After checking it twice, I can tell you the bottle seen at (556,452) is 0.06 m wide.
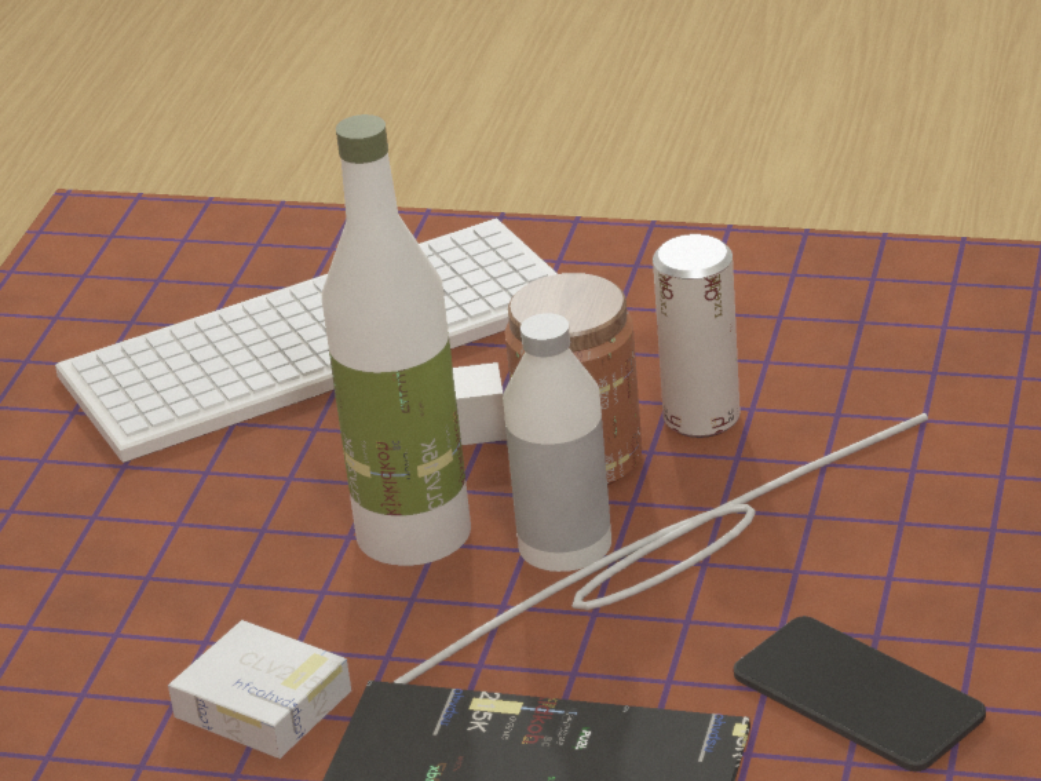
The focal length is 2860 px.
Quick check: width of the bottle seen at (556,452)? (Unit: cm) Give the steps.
True size = 6.0 cm (from the question)
No estimate is needed, so the answer is 6.0 cm.
